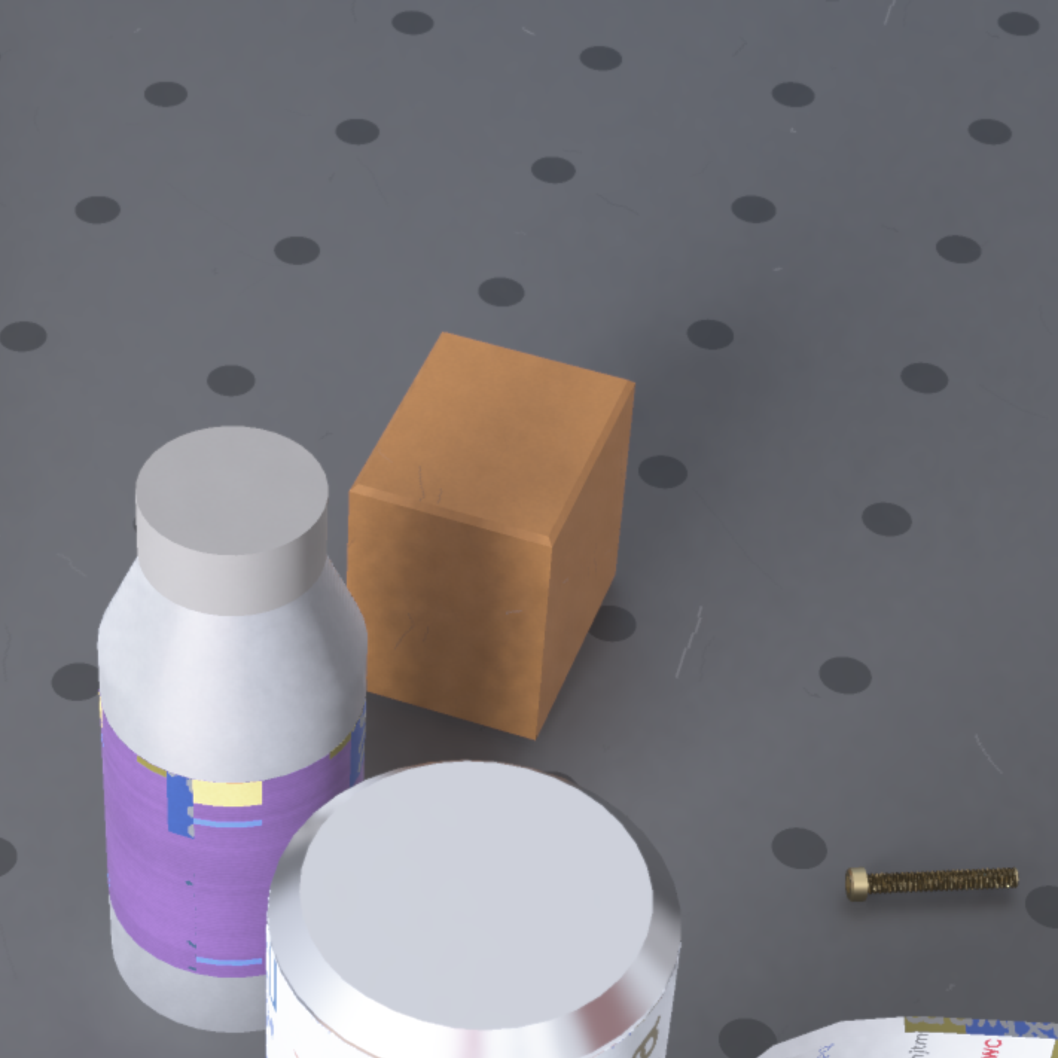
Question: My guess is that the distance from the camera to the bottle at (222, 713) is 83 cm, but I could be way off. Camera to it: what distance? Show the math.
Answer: Physical size: about 4.3 cm
Endpoints: (101, 729), (363, 729)
Apparent size = 363 - 101 = 262 px
Focal length: about 3270 px
Depth = focal length * physical size / apparent size = 3270 * 4.3 / 262 = 53.7 cm
